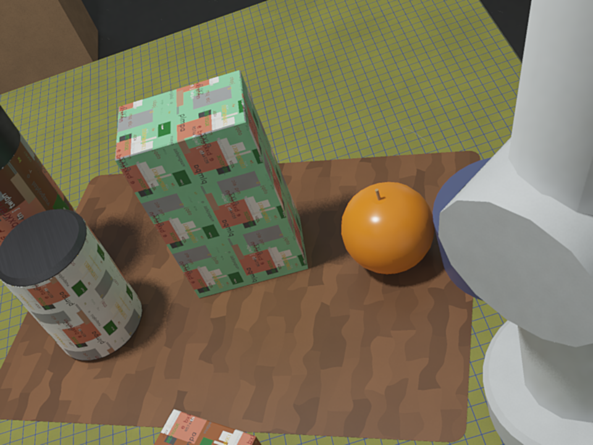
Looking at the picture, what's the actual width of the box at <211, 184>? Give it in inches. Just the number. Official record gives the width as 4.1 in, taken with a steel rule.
4.1

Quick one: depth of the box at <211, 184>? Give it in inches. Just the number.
21.7

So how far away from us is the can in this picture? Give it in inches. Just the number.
22.1

